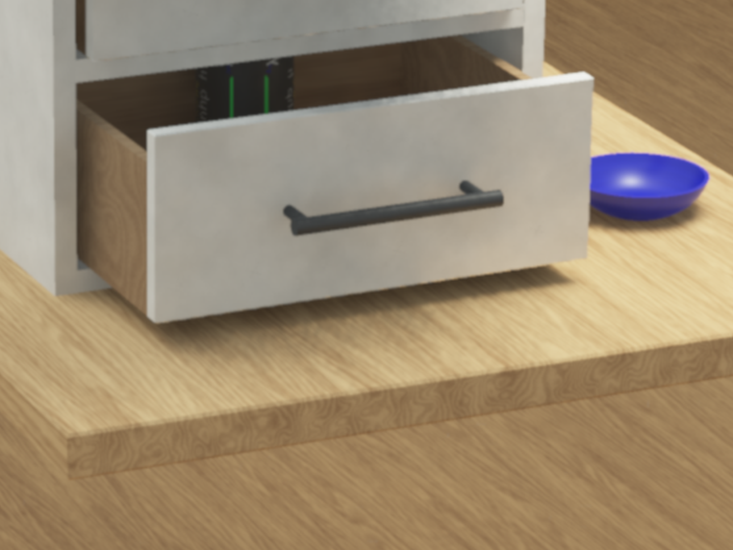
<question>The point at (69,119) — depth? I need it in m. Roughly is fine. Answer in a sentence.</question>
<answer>The point at (69,119) is at a depth of 2.8 m.</answer>
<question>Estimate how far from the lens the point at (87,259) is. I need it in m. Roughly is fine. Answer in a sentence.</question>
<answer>The point at (87,259) is at a depth of 2.8 m.</answer>
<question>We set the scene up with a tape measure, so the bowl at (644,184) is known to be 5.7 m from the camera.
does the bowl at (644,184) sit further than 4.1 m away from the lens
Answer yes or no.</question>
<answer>Yes</answer>
